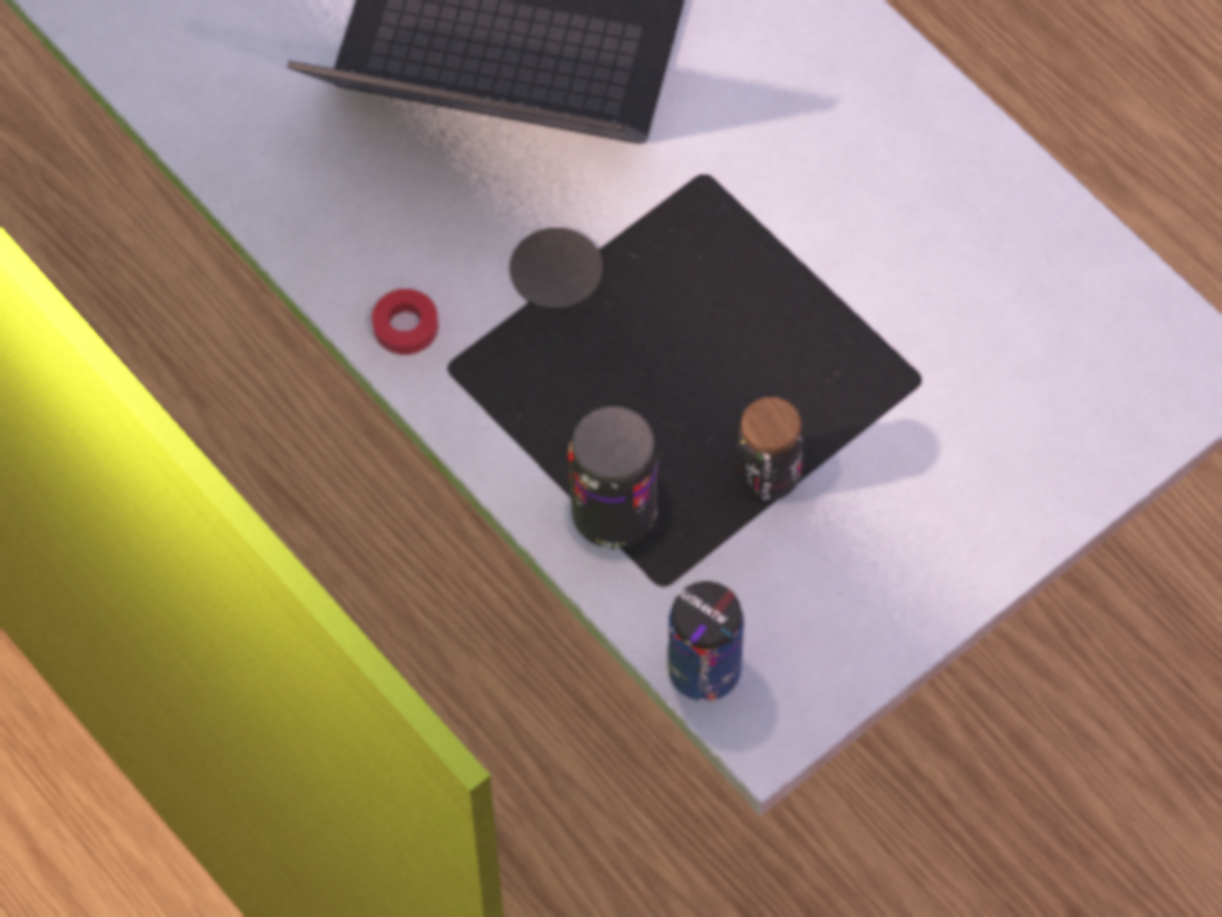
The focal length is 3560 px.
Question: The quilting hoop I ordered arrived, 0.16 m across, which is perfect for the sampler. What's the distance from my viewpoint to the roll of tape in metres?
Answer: 3.47

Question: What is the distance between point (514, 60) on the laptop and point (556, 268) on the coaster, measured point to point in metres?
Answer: 0.25

